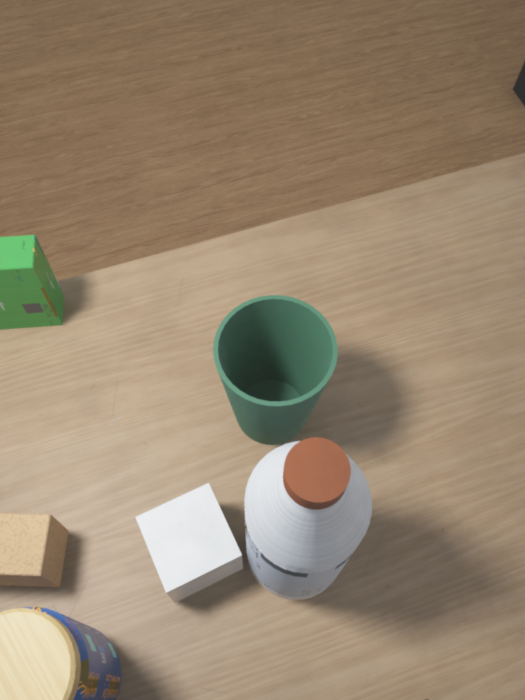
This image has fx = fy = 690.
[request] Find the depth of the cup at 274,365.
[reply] 507 mm
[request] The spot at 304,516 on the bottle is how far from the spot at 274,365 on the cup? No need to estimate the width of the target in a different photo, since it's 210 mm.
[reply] 197 mm
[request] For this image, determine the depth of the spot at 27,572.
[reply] 416 mm
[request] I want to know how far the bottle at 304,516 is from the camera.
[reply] 322 mm
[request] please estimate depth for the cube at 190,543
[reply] 423 mm
